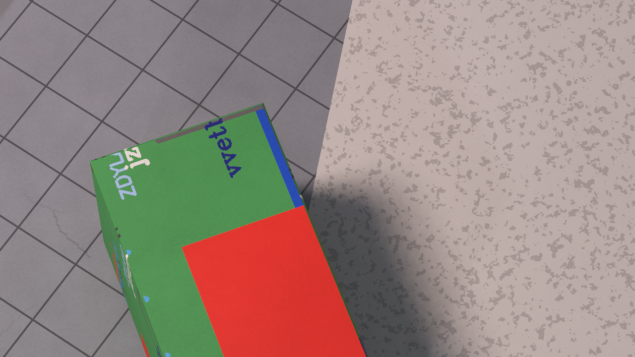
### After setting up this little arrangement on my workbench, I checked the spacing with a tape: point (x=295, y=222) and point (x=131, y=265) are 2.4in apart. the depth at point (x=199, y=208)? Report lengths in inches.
35.1in

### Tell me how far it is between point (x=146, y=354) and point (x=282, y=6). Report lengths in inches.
6.4in

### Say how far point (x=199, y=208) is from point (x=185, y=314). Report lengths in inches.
1.6in

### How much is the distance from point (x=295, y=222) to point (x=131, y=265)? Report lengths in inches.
2.4in

